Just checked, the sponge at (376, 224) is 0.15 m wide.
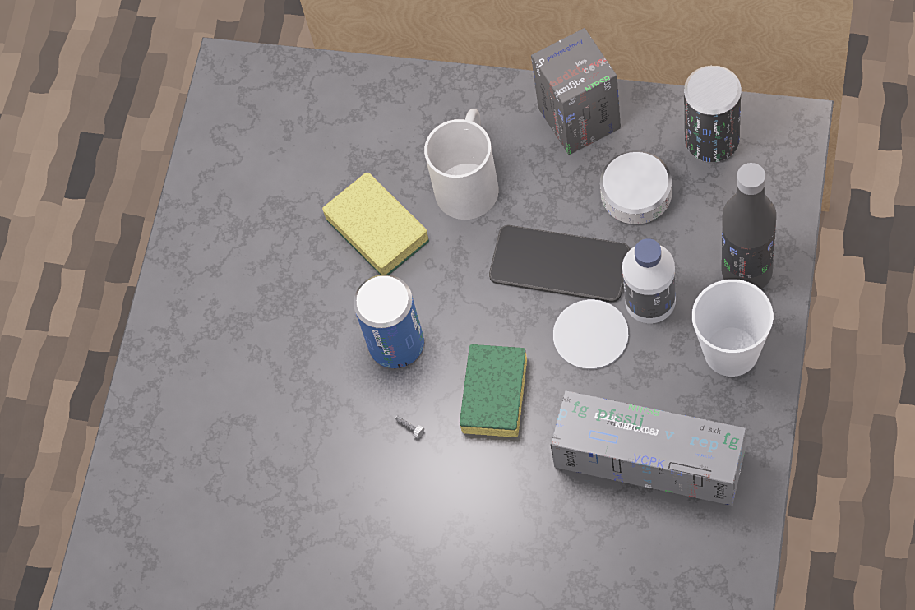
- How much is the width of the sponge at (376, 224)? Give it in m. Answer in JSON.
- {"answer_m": 0.15}
